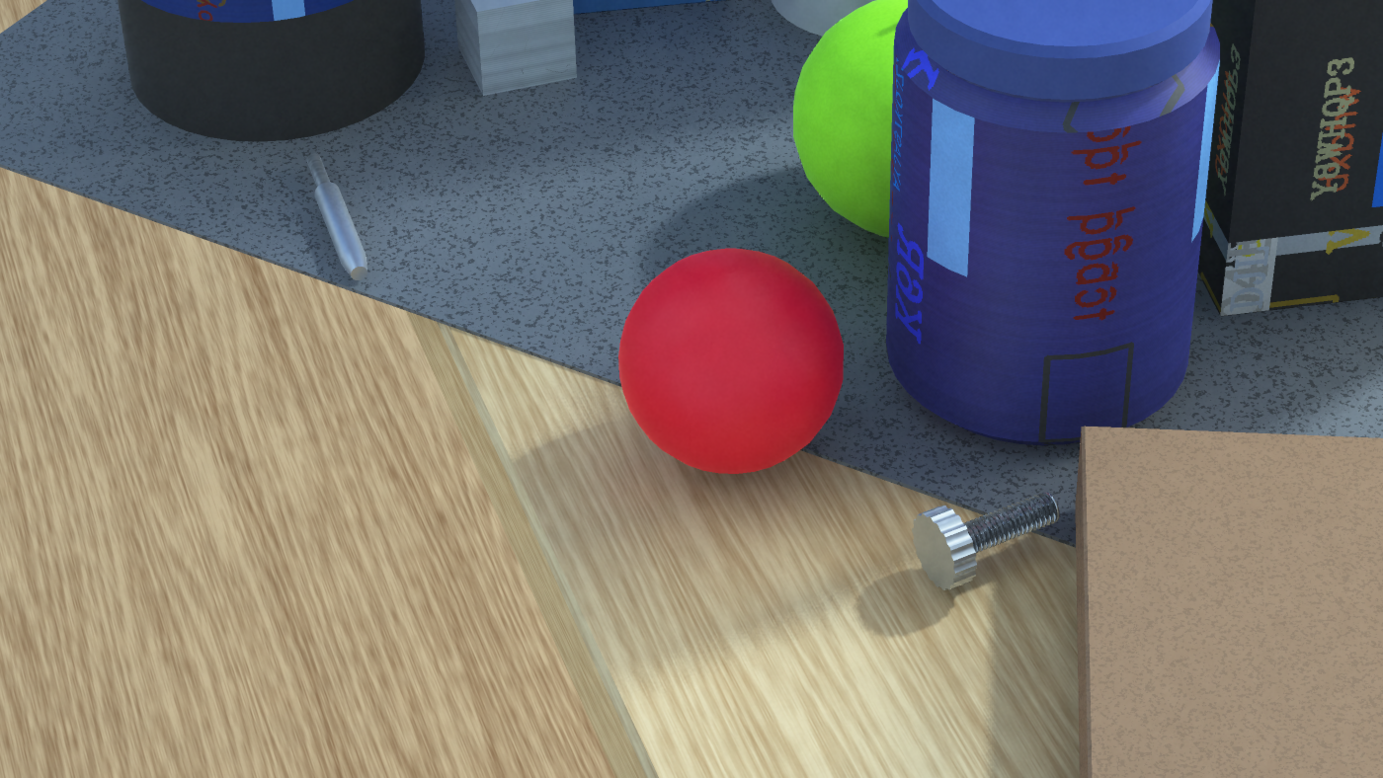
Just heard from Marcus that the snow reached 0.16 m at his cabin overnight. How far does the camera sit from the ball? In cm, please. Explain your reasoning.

True size ≈ 5.4 cm
Edge pixels: (618, 361), (843, 361)
Size in the image = 843 - 618 = 225 px
Focal length ≈ 3030 px
Depth = focal length × true size / size in the image = 3030 × 5.4 / 225 = 72.7 cm
